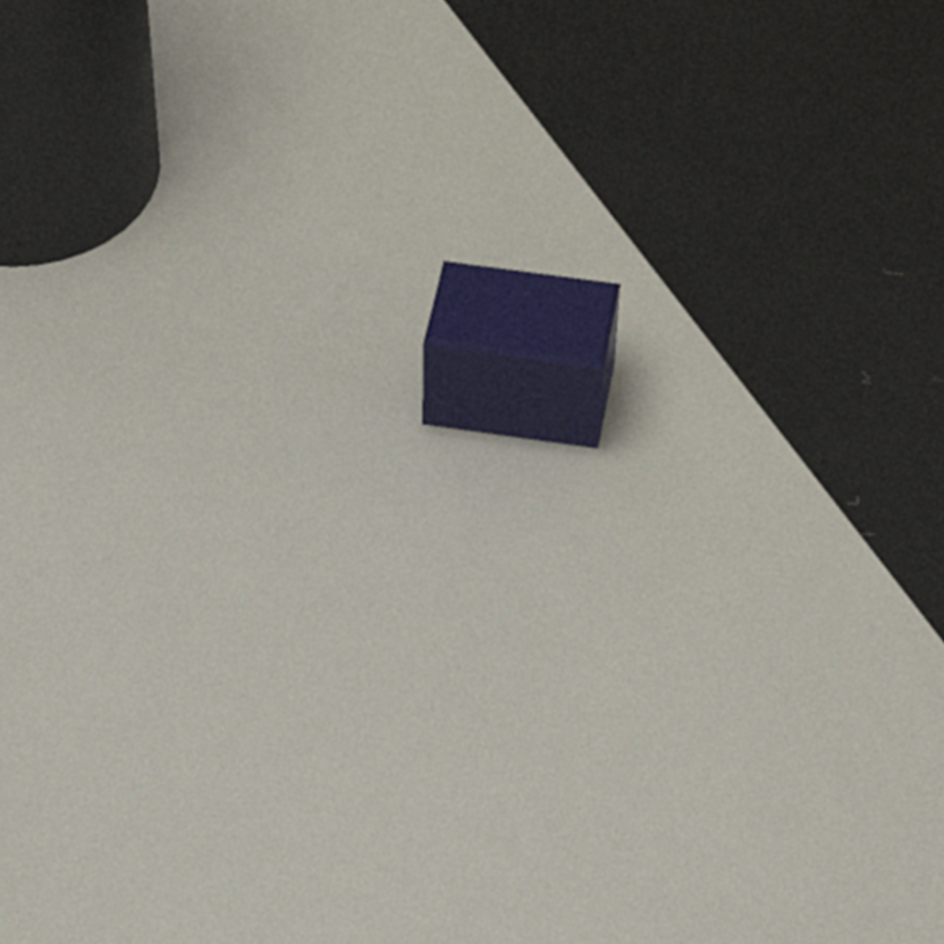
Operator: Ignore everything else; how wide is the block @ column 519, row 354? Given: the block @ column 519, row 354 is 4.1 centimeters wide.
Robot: 4.1 centimeters
